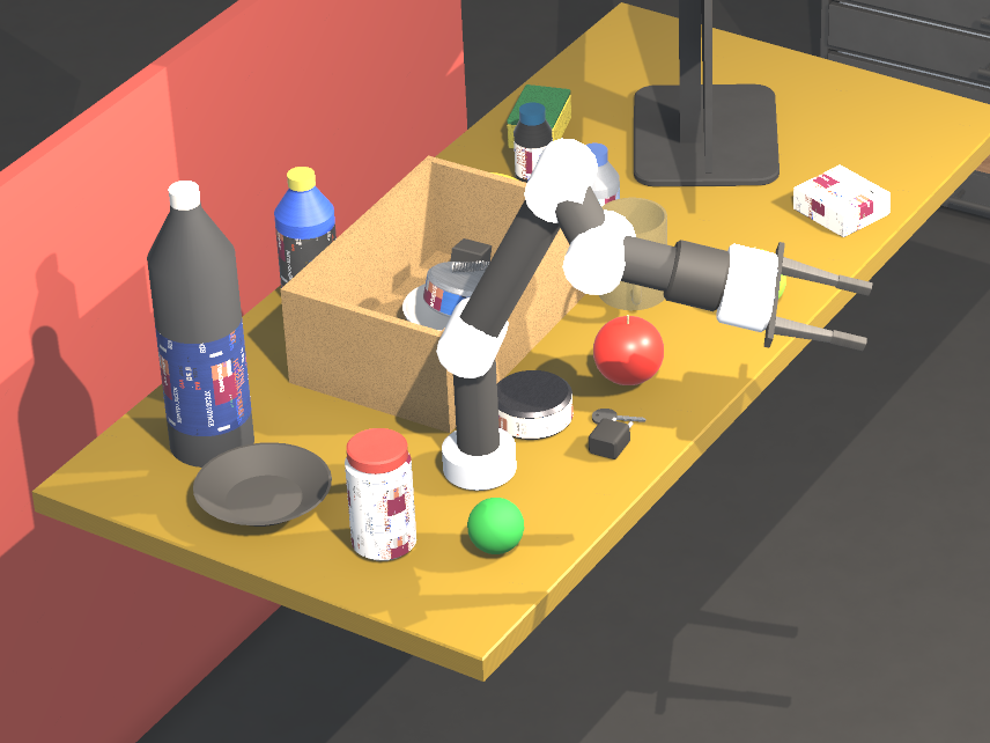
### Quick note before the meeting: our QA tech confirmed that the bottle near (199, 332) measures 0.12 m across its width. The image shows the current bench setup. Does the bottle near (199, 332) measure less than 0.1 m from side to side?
no

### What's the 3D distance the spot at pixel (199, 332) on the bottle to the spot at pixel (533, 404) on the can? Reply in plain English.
I get 0.5 m.

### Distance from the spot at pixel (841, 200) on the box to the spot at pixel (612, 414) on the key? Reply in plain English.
I get 0.63 m.

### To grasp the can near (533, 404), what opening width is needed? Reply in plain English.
0.1 m

